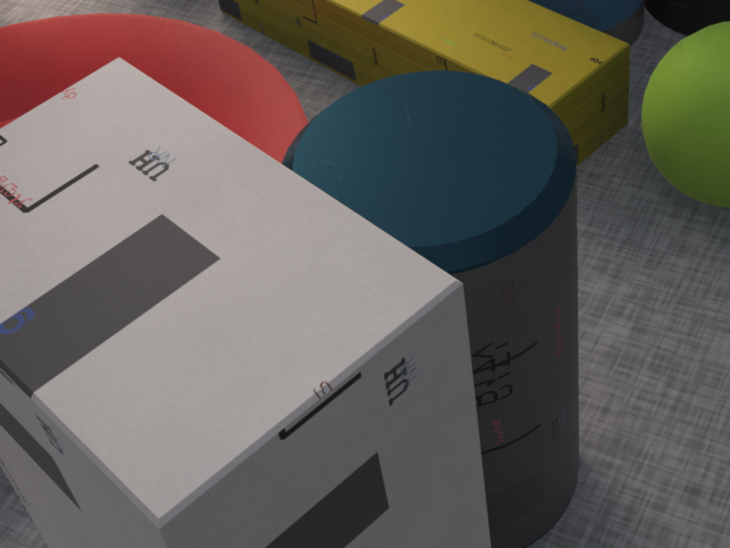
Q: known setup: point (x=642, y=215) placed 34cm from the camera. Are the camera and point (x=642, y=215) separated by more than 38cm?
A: No
